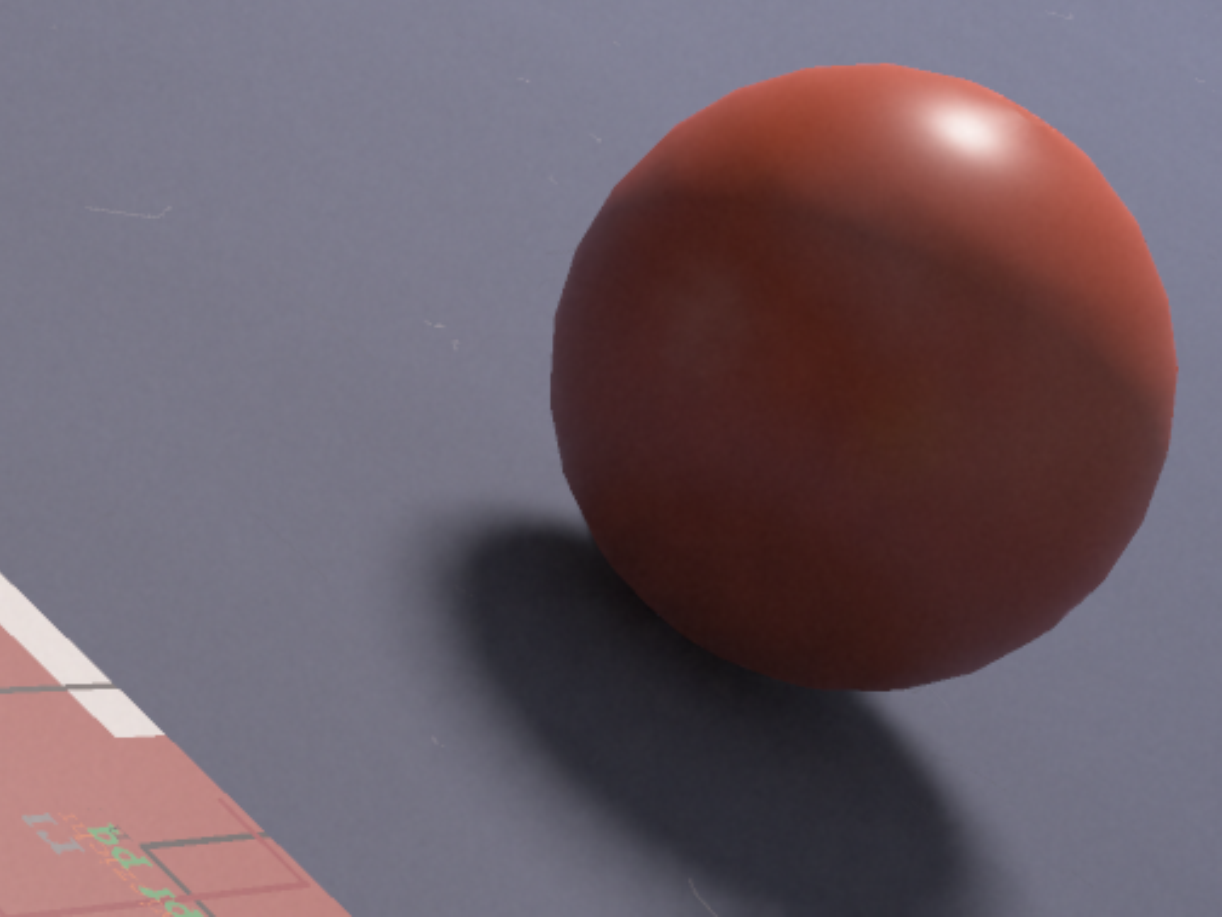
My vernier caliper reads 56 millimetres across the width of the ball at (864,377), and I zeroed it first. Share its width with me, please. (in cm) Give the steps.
Physical size = 5.6 cm (from the question)
There's nothing to calculate: the width is 5.6 cm.
